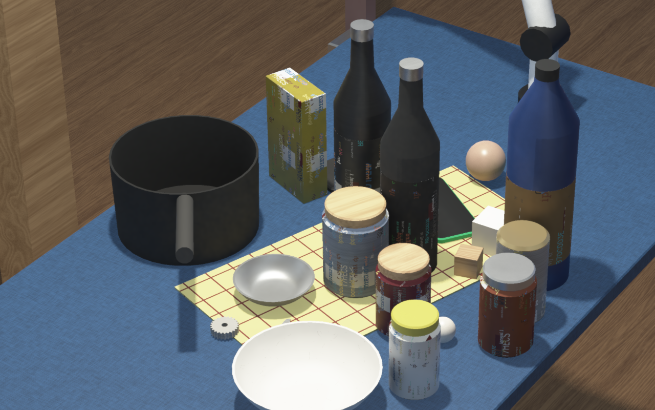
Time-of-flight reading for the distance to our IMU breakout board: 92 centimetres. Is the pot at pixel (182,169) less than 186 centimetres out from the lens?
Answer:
no
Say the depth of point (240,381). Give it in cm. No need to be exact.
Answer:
around 222 centimetres
